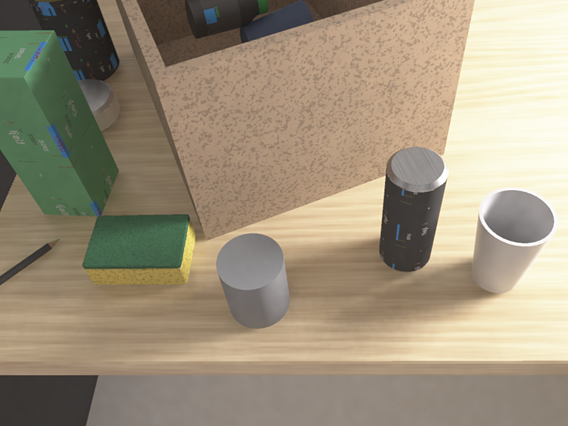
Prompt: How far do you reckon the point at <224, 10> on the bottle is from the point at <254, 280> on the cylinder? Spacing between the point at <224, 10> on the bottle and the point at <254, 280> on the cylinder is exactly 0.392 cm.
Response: About 0.392 m, going by the photo. Is 0.392 cm a typo?

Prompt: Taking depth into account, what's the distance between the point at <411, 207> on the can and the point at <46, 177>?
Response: about 0.39 m

